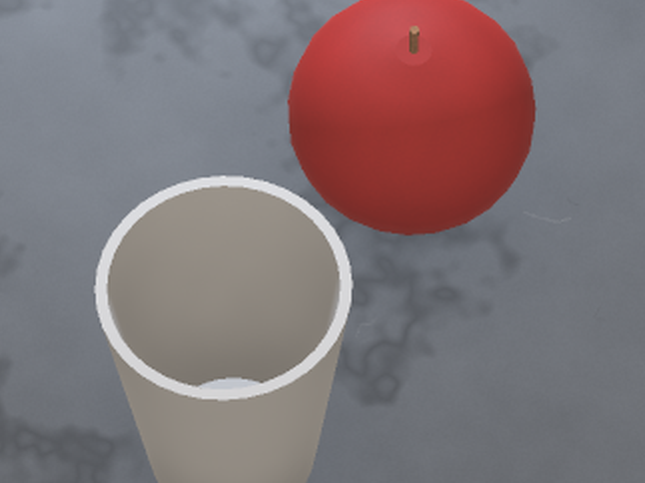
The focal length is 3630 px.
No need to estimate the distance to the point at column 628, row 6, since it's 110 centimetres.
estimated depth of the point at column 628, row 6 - 110 centimetres
